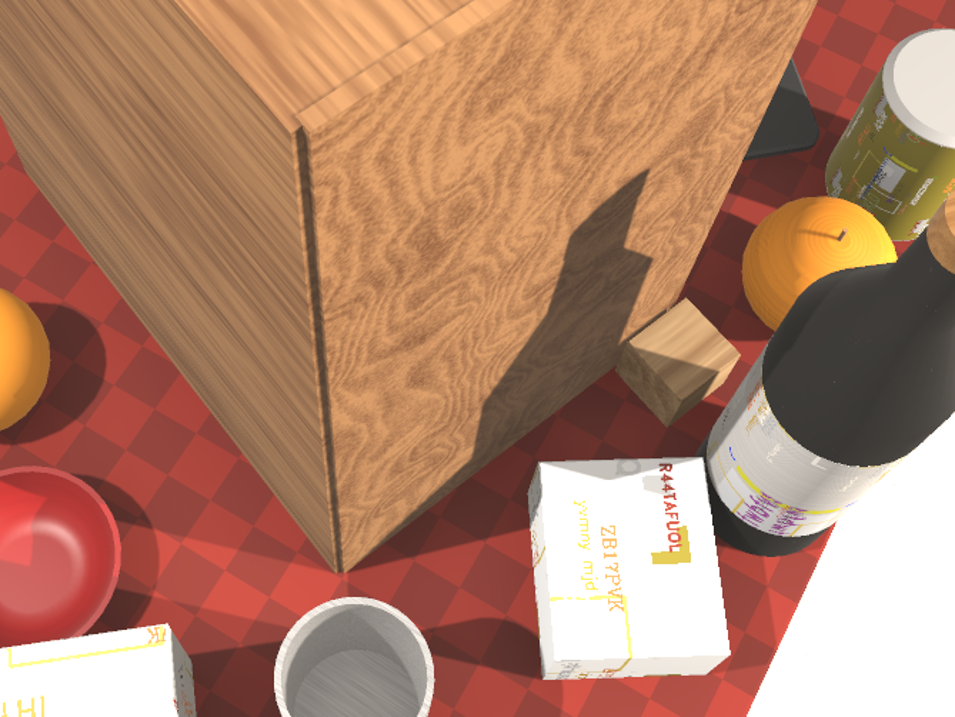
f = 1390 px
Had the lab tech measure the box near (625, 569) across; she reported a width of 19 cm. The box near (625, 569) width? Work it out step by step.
Actual span ≈ 19.0 cm (your figure)
There's nothing to calculate: the width is 19.0 cm.
